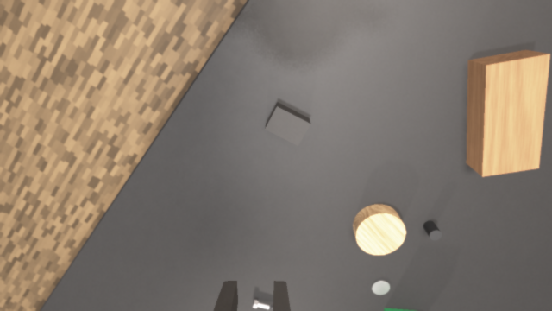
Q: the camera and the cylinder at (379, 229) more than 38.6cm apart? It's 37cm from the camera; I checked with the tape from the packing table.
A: no
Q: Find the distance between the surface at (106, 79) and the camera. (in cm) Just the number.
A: 100.9
